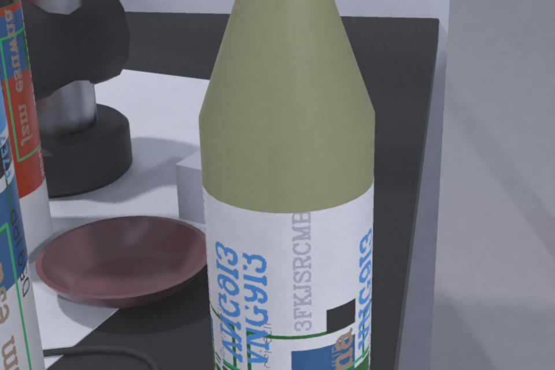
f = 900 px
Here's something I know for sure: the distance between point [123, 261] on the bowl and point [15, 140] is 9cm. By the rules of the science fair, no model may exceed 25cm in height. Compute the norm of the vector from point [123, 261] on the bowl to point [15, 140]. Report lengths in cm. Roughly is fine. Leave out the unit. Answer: 9
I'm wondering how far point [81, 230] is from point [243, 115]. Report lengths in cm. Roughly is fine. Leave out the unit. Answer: 25
